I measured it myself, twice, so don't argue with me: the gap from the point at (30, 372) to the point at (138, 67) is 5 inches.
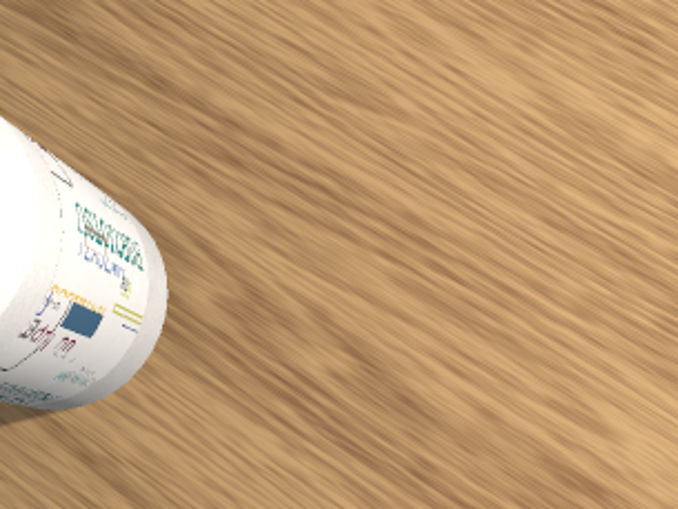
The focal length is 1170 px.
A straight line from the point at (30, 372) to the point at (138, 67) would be 5 inches long.
